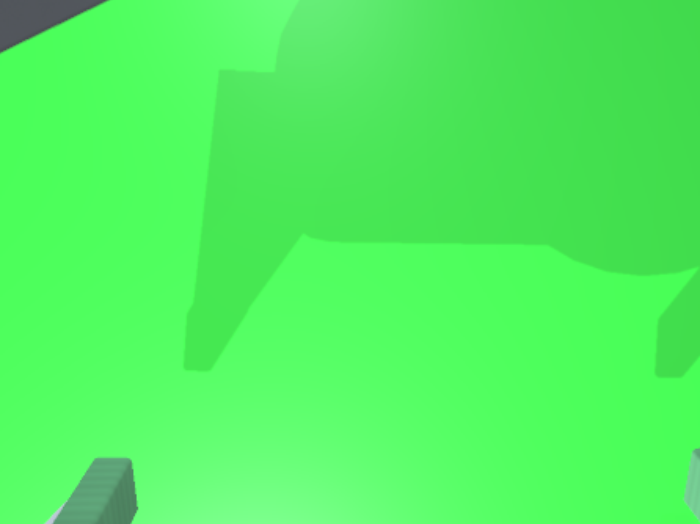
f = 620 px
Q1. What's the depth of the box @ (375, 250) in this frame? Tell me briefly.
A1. Estimated at 130 mm.

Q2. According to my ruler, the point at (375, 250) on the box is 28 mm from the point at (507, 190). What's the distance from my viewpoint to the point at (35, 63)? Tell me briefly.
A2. Depth: 122 mm.

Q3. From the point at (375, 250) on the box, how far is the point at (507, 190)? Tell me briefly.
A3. 28 mm, going by the figure you gave.

